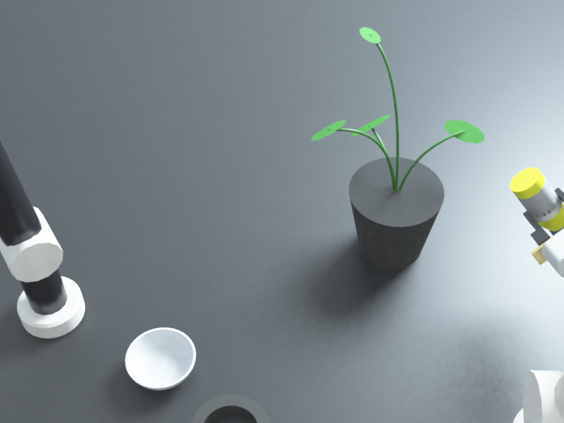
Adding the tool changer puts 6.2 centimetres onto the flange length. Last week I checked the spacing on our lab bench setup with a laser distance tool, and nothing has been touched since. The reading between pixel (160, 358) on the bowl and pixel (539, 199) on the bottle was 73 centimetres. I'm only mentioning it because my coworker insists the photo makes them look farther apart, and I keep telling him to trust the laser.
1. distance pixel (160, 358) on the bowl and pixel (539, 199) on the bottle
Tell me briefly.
73 centimetres
